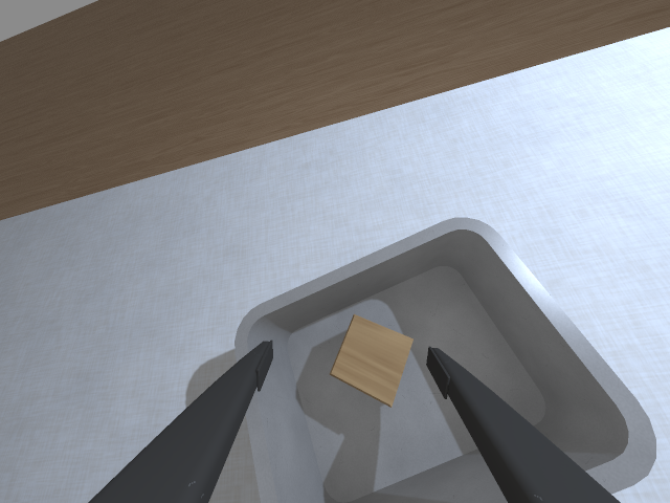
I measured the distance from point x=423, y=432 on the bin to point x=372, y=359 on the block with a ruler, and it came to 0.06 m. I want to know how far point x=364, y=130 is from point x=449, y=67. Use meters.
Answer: 1.437 metres
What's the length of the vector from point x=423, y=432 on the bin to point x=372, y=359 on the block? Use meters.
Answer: 0.06 metres
